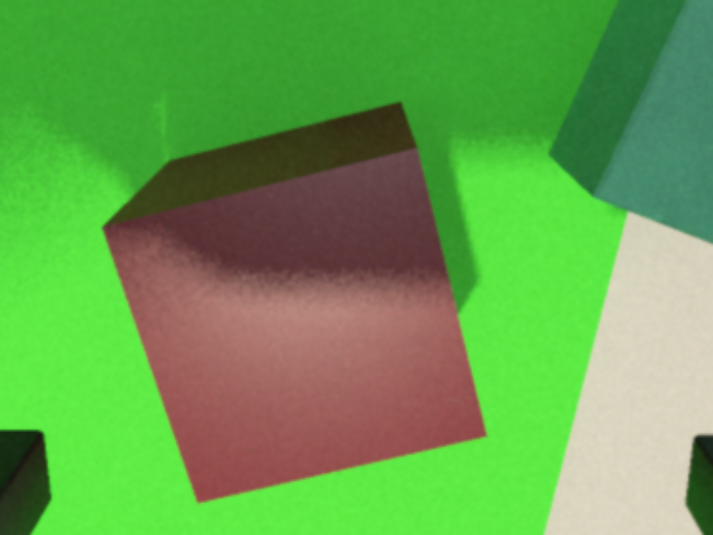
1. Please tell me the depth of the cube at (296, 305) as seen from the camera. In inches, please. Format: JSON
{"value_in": 5.8}
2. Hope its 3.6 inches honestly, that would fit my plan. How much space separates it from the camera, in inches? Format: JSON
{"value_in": 5.8}
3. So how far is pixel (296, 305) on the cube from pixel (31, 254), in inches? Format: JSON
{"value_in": 3.3}
